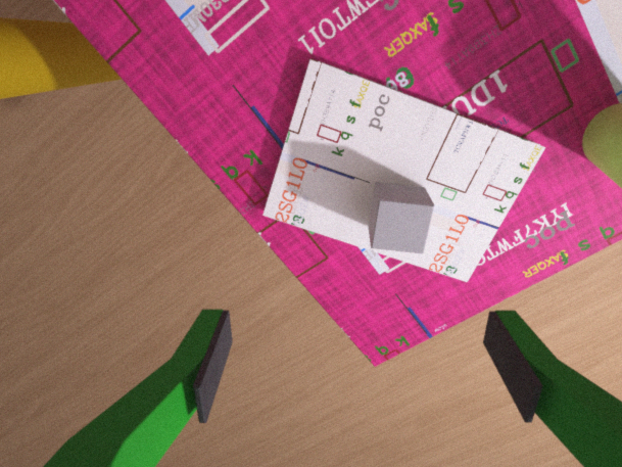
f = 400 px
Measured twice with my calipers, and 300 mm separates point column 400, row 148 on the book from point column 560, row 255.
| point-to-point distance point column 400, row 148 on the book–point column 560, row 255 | 300 mm |
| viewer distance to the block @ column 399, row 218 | 478 mm |
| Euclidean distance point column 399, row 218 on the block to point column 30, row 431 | 2440 mm |
